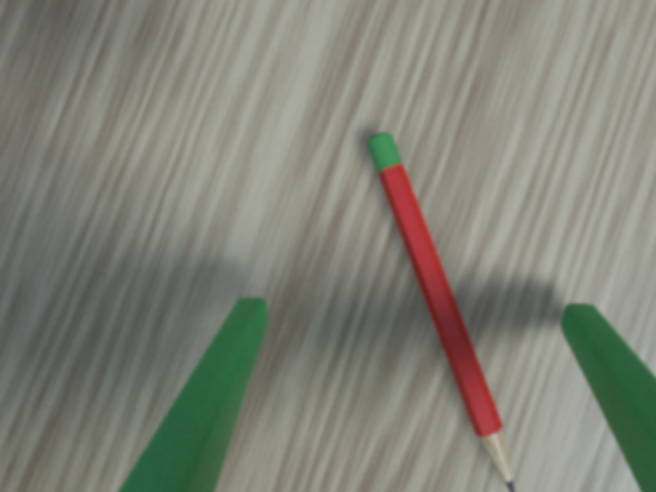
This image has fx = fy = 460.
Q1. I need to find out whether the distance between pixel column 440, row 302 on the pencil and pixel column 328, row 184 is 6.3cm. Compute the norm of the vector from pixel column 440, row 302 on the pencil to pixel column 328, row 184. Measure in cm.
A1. 4.5cm

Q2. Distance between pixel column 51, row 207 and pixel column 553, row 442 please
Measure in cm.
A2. 15.8cm

